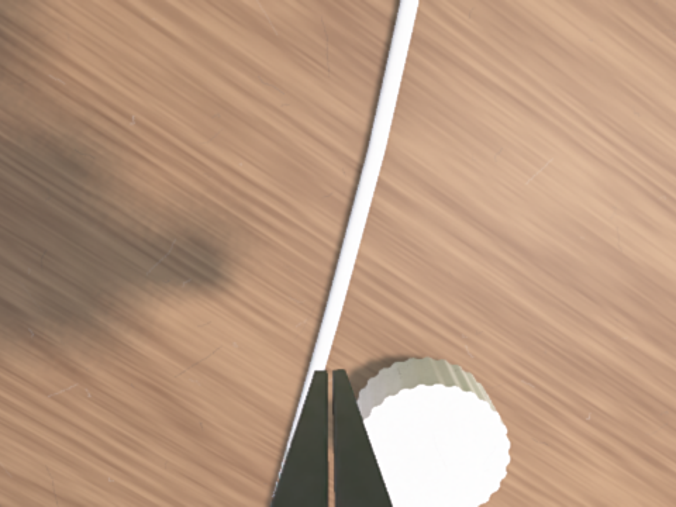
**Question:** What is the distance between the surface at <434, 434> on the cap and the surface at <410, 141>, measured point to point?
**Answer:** 9.4 cm.

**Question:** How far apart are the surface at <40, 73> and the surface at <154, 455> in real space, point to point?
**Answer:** 13.6 cm.

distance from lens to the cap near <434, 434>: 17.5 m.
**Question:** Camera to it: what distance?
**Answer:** That 17.5 m doesn't fit this picture. I'd estimate 17.5 cm.

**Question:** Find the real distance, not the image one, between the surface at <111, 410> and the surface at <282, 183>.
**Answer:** 10.3 cm.

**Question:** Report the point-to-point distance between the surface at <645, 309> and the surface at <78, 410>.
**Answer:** 20.1 cm.

